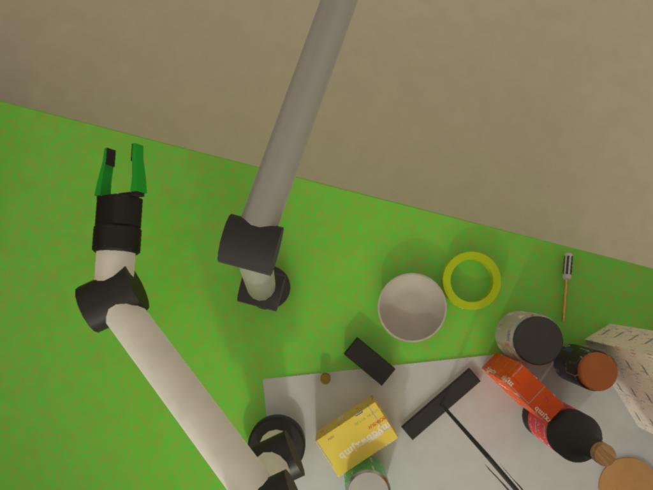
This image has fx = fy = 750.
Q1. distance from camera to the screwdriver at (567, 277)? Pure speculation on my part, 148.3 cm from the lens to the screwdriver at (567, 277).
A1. About 134.1 cm

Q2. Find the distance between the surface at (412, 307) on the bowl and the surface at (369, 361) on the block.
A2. About 12.4 cm

